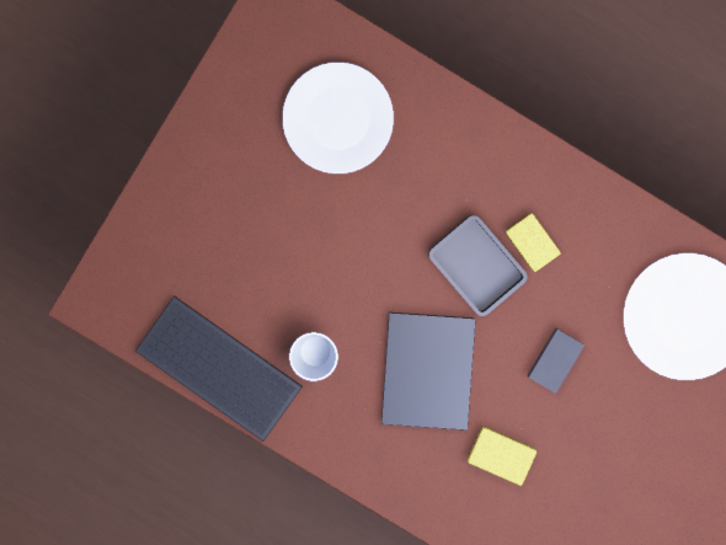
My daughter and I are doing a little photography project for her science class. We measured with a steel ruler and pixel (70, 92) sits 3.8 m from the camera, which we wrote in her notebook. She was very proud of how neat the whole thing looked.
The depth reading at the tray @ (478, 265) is 3.19 m.
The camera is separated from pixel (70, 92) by 3.8 m.
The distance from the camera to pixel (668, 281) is 3.19 m.
